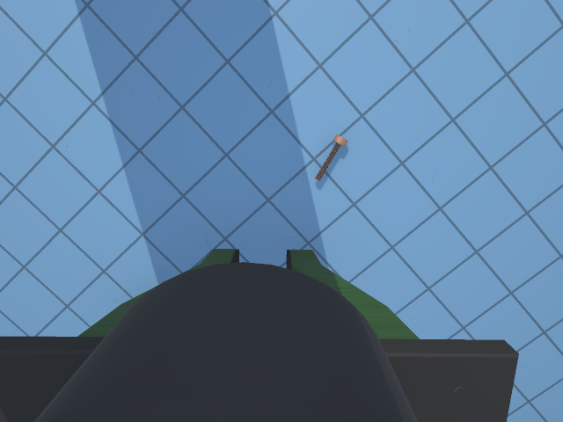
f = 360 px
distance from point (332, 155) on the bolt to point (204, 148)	5 centimeters
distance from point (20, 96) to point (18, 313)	10 centimeters
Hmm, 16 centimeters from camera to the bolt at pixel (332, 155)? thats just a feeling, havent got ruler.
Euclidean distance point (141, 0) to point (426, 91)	12 centimeters
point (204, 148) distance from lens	15 centimeters
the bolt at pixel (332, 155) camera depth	15 centimeters
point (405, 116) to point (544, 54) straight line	6 centimeters
